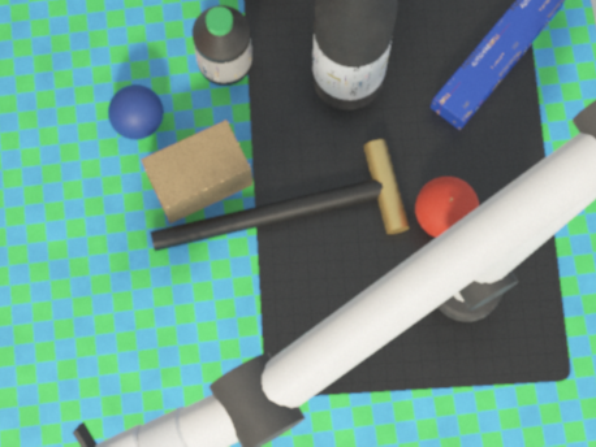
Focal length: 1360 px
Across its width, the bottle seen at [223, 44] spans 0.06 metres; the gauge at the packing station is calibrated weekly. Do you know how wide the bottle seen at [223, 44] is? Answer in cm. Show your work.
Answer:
Real span ≈ 6.0 cm (given)
There's nothing to calculate: the width is 6.0 cm.
